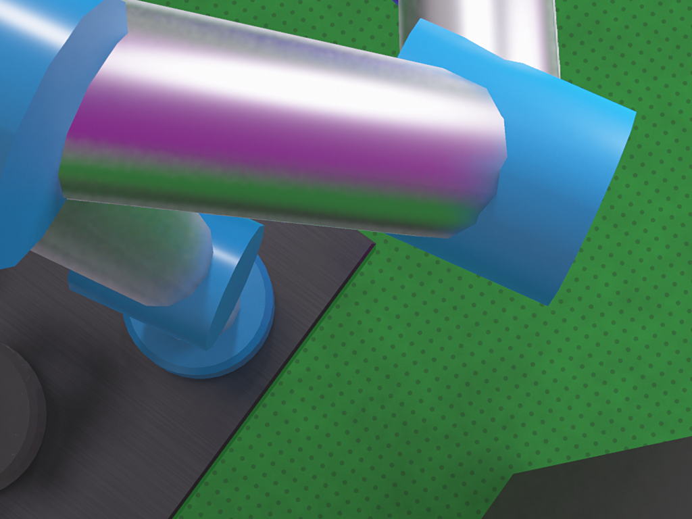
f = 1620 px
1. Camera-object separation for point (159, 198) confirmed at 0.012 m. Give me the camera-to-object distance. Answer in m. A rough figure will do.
That 0.012 m doesn't fit this picture. I'd estimate 0.41 m.
